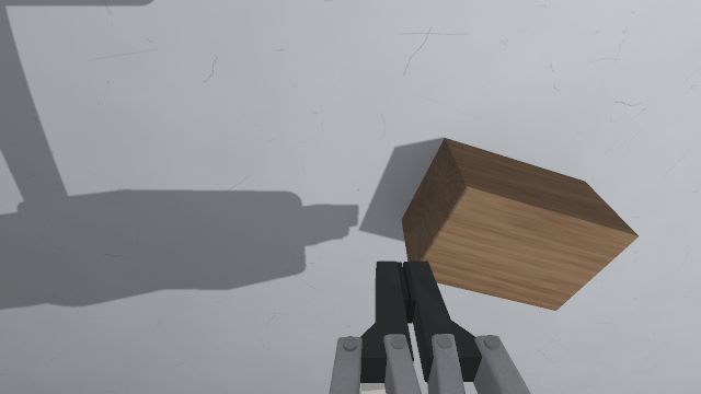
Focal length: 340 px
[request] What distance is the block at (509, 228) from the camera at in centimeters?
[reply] 14
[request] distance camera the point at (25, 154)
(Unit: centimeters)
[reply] 17.5
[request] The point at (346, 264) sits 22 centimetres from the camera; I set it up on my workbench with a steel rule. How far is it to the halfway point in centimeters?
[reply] 11
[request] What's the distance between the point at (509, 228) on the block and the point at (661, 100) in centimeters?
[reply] 9.3
